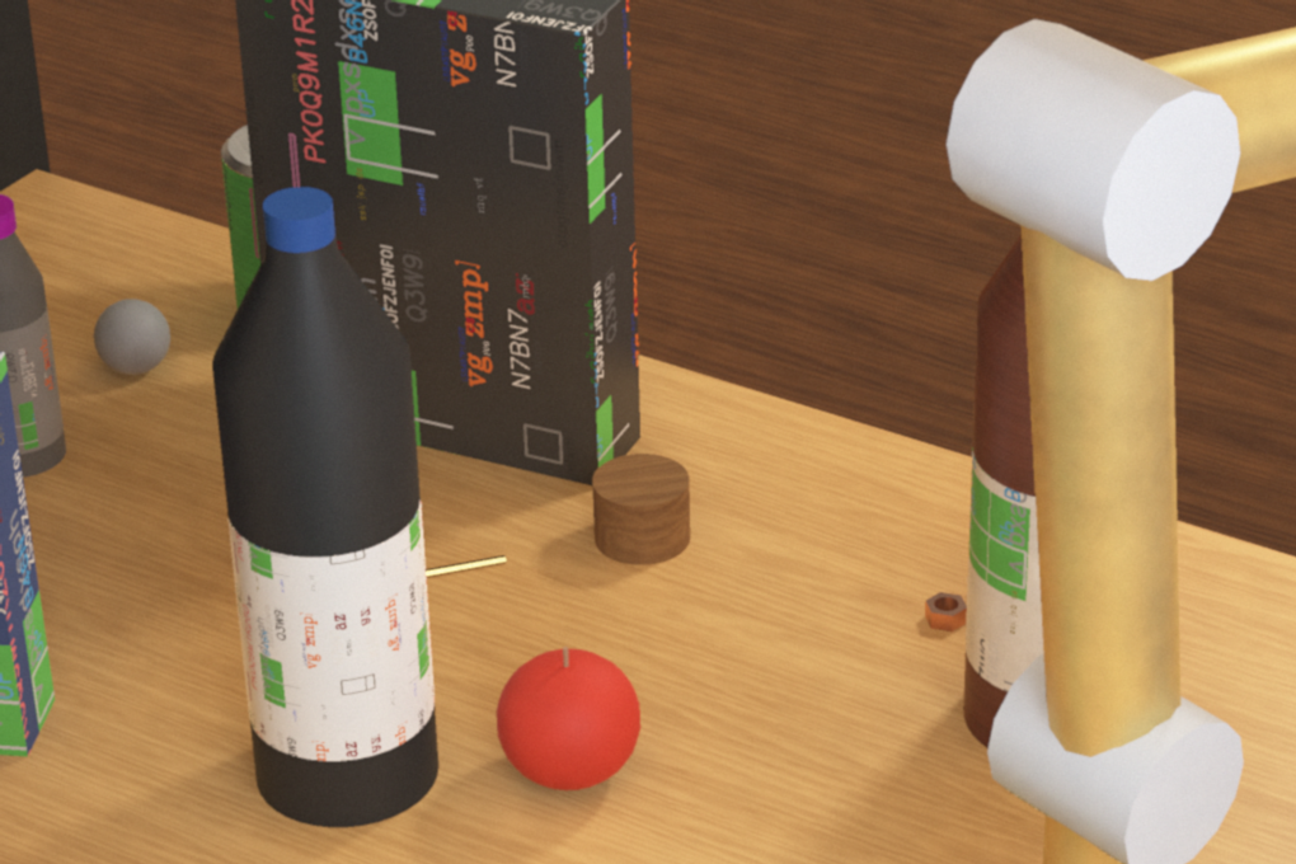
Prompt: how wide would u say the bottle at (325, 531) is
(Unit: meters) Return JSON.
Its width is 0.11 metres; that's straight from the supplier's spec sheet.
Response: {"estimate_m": 0.11}

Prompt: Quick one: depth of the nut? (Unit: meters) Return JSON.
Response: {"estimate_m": 2.28}

